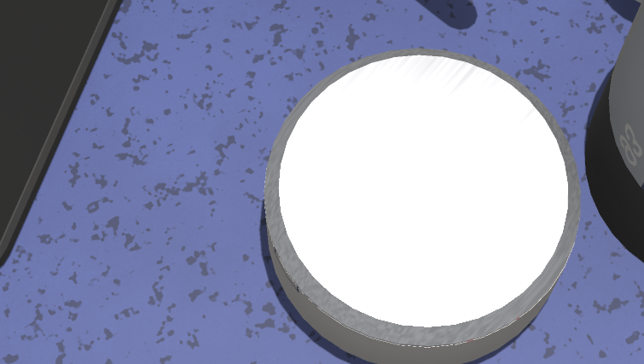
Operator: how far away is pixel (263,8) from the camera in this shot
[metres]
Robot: about 0.461 m
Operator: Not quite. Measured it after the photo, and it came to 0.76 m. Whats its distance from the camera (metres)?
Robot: 0.76 m
